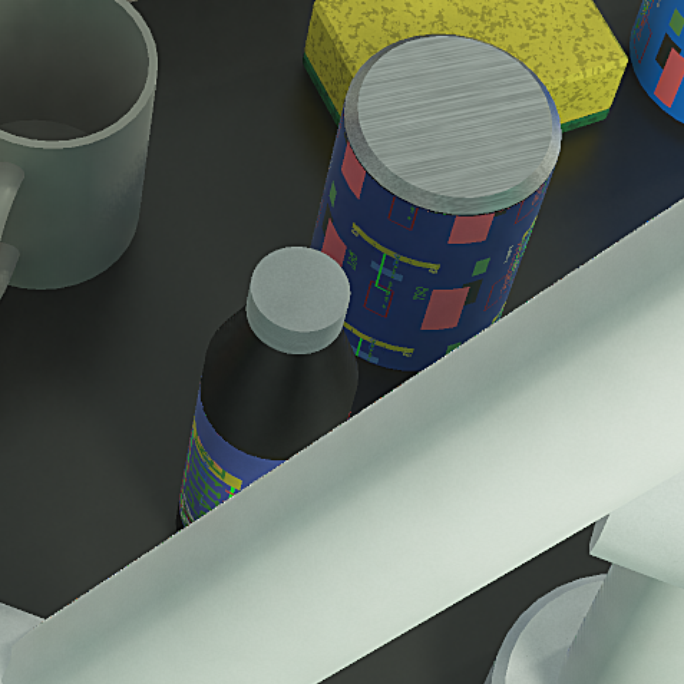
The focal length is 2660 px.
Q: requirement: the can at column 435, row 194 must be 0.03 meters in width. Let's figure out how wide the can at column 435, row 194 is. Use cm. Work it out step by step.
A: Distance from the camera: about 90.4 cm
Edges: (329, 169), (528, 236)
Size in pixels = sqrt((528 - 329)^2 + (236 - 169)^2) = 210 px
Actual size = distance from the camera * size in pixels / focal length = 90.4 * 210 / 2660 = 7.1 cm
